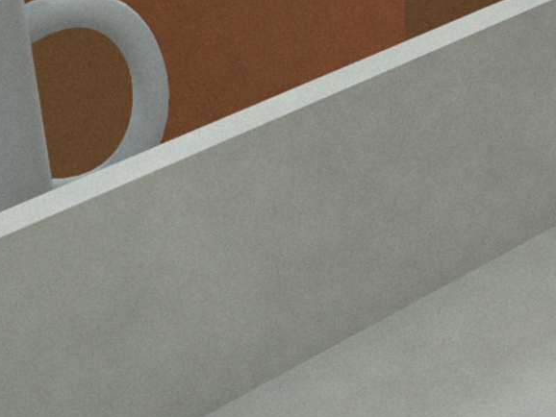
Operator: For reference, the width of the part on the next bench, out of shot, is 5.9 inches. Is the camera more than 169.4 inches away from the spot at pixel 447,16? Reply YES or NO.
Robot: NO
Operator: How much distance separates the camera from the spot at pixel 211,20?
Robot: The z-distance from the camera to the spot at pixel 211,20 is 63.4 inches.
